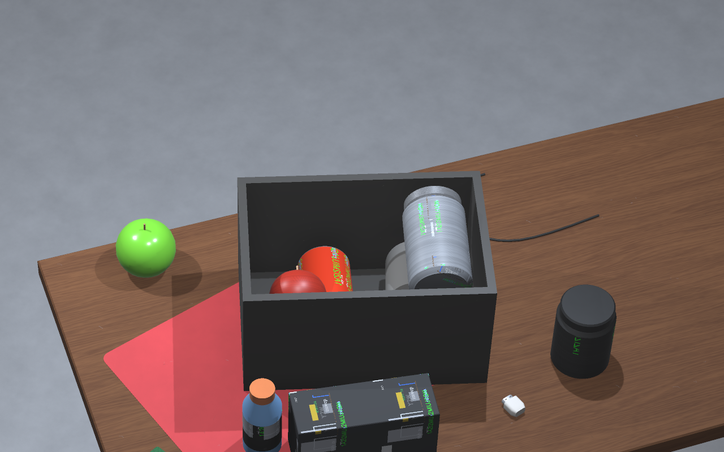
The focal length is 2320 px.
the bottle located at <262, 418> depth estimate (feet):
8.9
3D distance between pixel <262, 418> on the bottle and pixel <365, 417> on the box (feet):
0.4
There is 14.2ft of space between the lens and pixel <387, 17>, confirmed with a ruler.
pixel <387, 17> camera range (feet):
14.2
